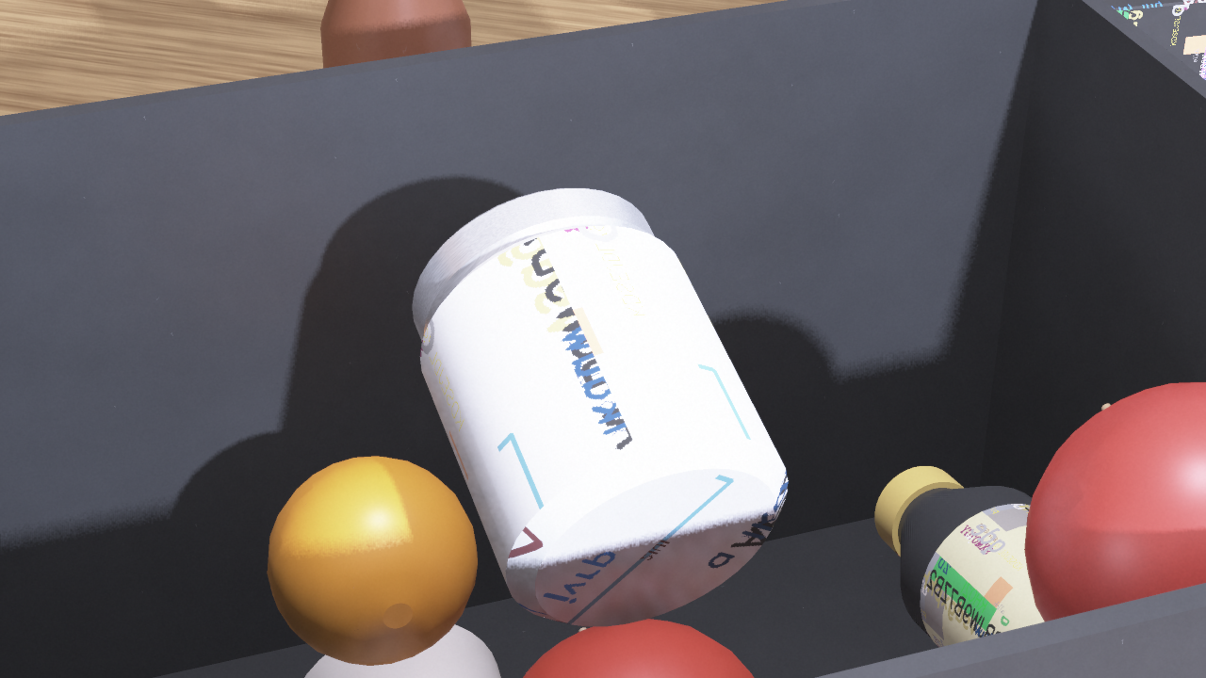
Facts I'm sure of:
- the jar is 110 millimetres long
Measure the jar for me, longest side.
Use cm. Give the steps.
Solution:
Actual span: about 11.0 cm (as stated)
No estimate is needed, so the answer is 11.0 cm.
